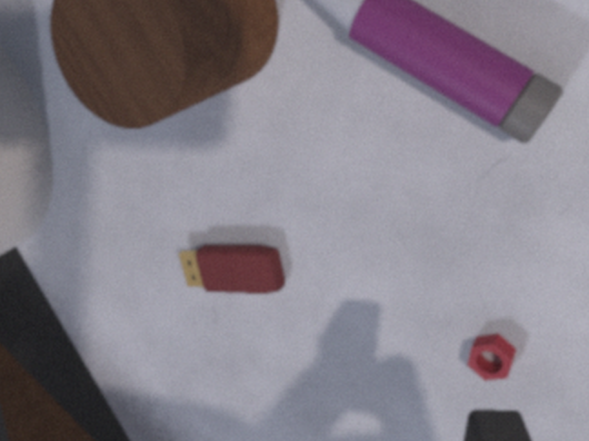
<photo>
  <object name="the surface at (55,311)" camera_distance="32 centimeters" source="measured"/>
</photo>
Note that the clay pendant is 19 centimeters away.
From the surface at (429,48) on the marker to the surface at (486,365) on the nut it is 10 centimeters.
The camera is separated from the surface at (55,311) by 32 centimeters.
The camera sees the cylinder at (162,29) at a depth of 17 centimeters.
